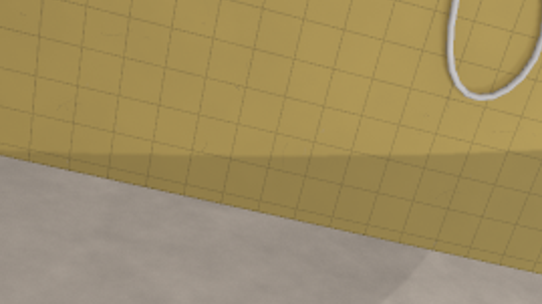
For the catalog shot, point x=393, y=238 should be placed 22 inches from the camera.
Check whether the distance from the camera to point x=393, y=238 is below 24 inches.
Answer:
Yes
